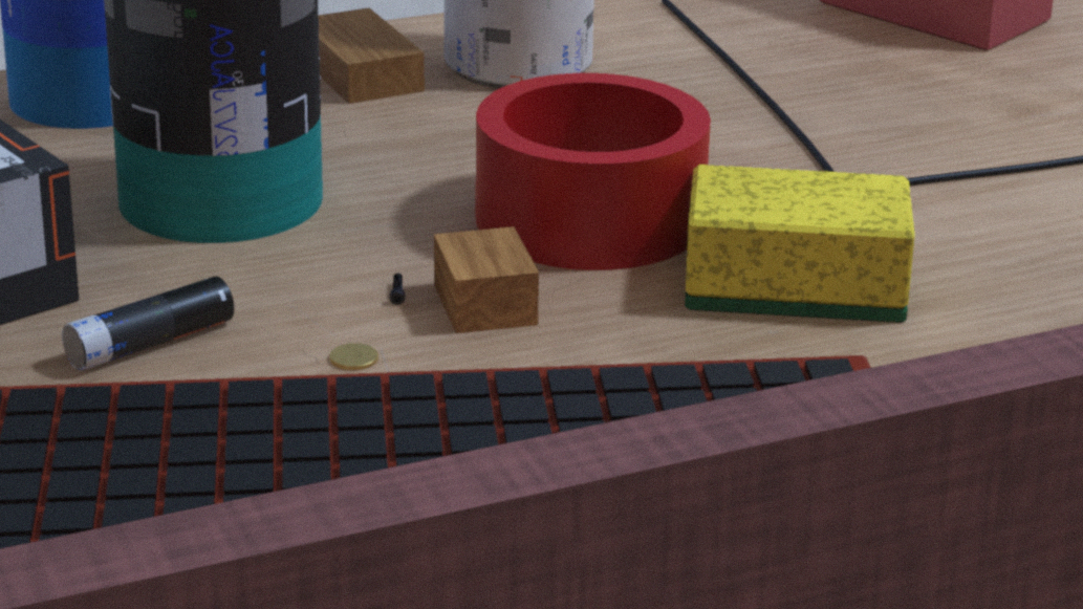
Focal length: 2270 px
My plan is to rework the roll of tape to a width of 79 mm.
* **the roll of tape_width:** 91 mm
